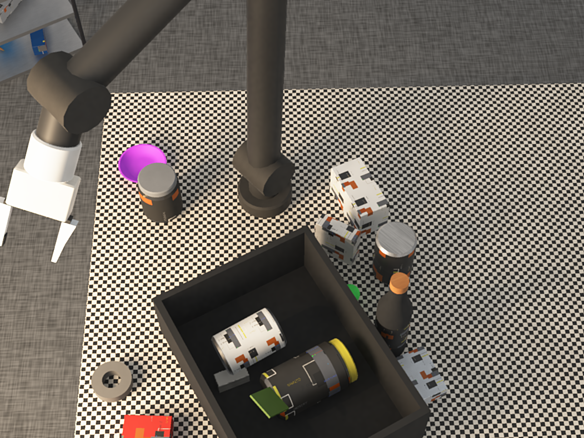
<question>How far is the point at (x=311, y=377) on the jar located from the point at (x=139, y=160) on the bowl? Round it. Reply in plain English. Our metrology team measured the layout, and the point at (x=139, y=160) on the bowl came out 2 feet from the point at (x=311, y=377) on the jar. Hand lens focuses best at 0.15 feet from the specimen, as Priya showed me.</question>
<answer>It comes to 2 feet.</answer>
